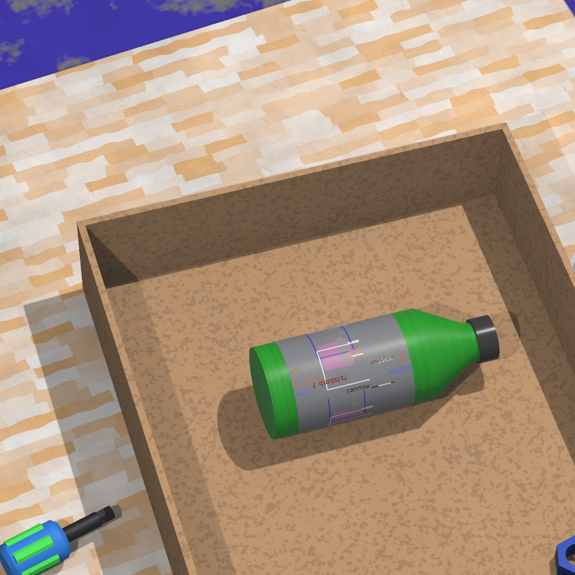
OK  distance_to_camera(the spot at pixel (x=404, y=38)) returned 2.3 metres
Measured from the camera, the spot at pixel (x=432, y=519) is 2 metres away.
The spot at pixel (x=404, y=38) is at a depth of 2.3 metres.
